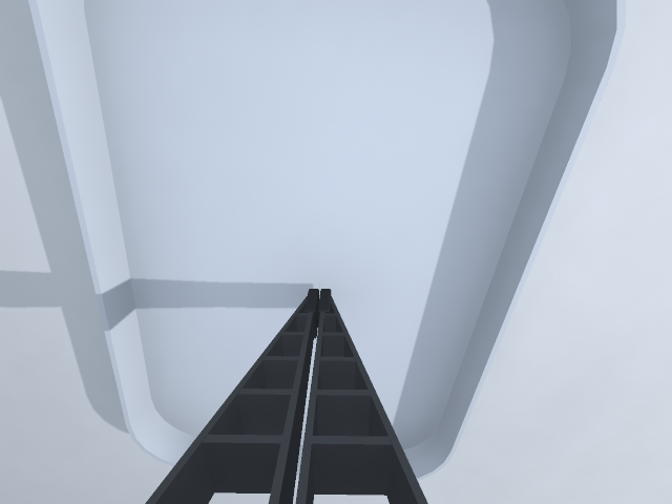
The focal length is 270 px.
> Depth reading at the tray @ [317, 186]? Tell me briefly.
The tray @ [317, 186] sits 12.9 cm from the camera.
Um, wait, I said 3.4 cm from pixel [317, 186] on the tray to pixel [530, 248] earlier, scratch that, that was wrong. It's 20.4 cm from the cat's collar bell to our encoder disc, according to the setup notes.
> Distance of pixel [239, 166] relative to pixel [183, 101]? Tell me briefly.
Going straight from pixel [183, 101] to pixel [239, 166] covers 3.4 cm.
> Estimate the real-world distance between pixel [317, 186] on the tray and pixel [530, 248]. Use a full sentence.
In the real scene, pixel [317, 186] on the tray and pixel [530, 248] are separated by 10 cm, point to point.
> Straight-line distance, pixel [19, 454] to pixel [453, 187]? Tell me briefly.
The straight-line distance between pixel [19, 454] and pixel [453, 187] is 34.9 cm.
